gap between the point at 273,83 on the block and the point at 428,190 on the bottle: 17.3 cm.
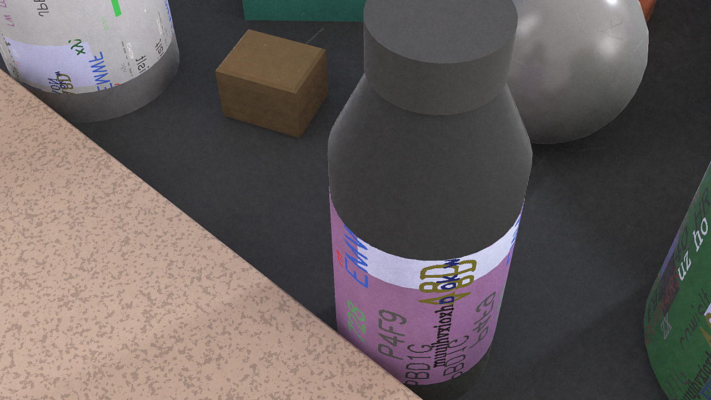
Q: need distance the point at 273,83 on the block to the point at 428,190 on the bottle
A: 17.3 cm
